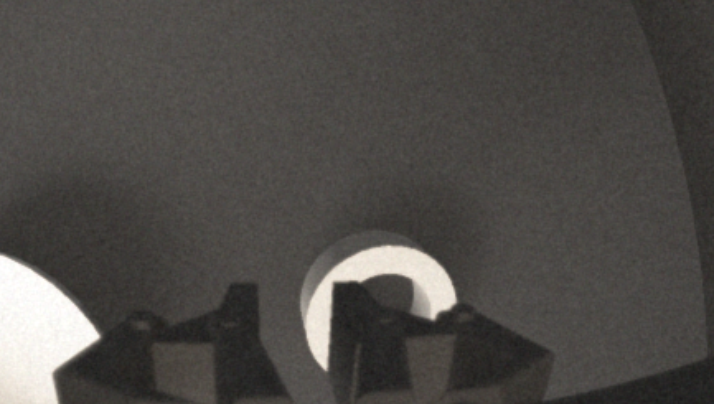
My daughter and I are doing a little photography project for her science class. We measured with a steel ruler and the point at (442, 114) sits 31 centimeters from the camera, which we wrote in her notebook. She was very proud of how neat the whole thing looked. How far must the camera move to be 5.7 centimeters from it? 25.3 centimeters
